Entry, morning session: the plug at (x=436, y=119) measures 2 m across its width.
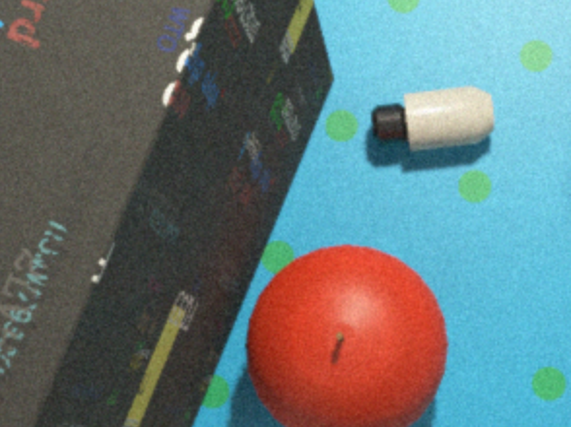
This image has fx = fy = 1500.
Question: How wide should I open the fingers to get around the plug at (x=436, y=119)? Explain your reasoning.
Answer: 2 m can't be right, so I'll go by the picture.
Distance ≈ 58.5 cm
Edge pixels: (429, 92), (435, 146)
Apparent size = √((435 − 429)² + (146 − 92)²) = 54 px
True size = distance × apparent size / focal length = 58.5 × 54 / 1500 = 2.1 cm
